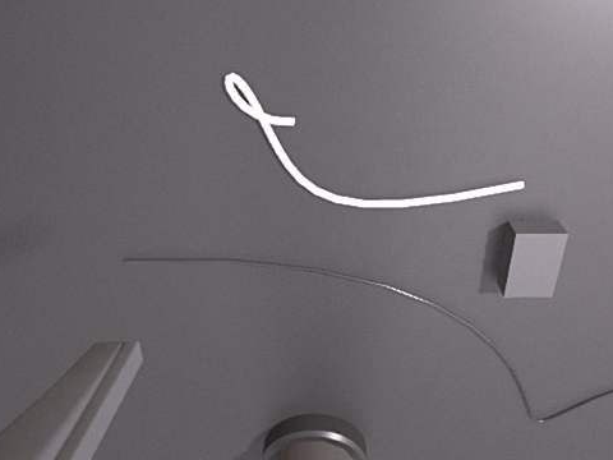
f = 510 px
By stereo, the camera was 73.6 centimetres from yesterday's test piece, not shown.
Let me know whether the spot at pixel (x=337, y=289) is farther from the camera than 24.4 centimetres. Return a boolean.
true
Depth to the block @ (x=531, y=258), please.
31.8 centimetres
